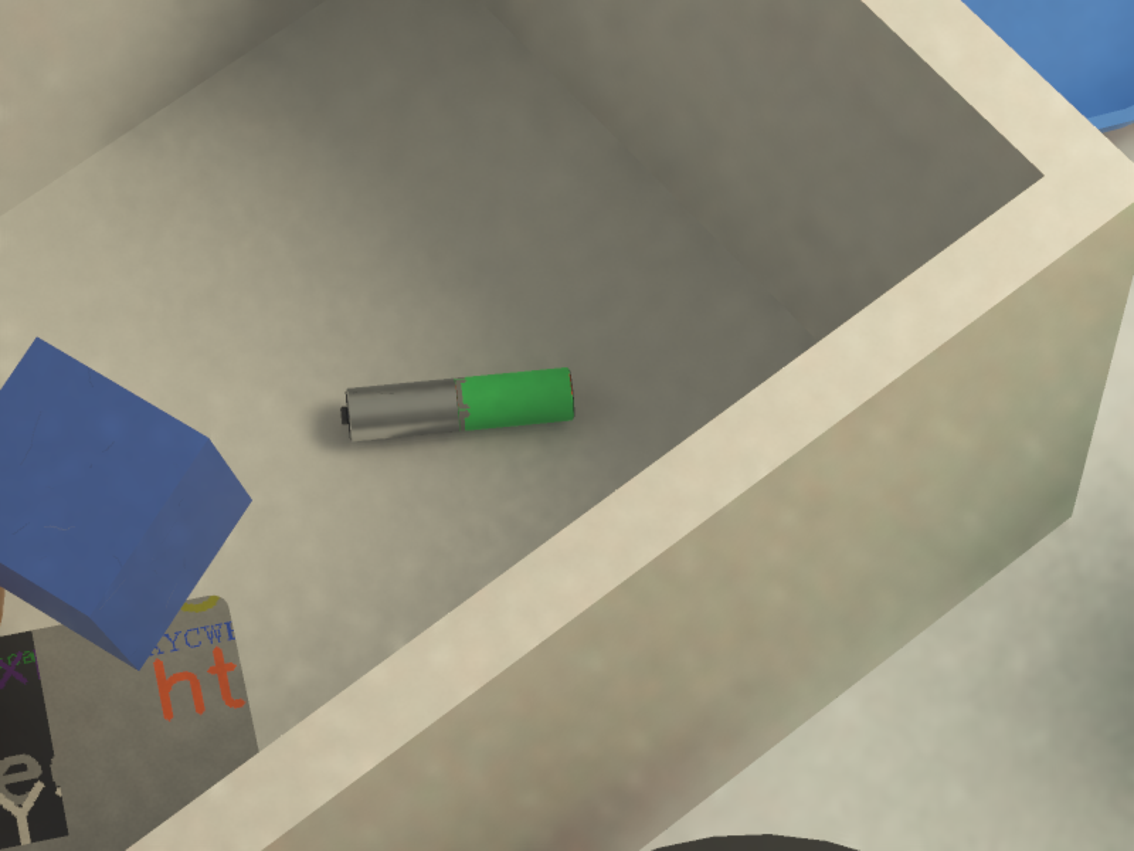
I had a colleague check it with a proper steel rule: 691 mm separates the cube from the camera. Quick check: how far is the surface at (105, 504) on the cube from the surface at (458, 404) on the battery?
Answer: Approximately 116 mm.
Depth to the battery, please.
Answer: Approximately 790 mm.
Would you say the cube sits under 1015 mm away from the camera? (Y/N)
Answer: Y.
